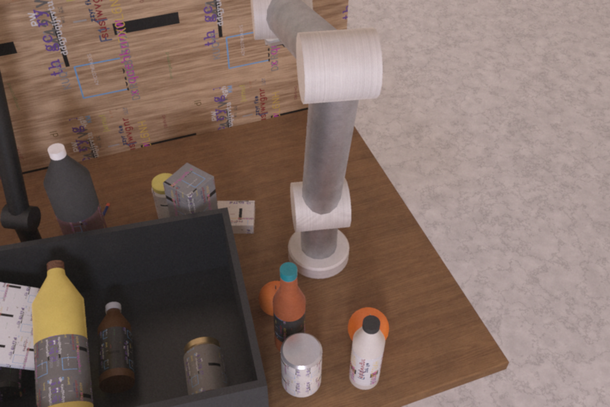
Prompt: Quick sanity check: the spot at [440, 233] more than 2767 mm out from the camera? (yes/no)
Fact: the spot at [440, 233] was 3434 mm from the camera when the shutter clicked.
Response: yes

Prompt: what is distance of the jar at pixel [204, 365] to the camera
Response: The camera is separated from the jar at pixel [204, 365] by 1477 mm.

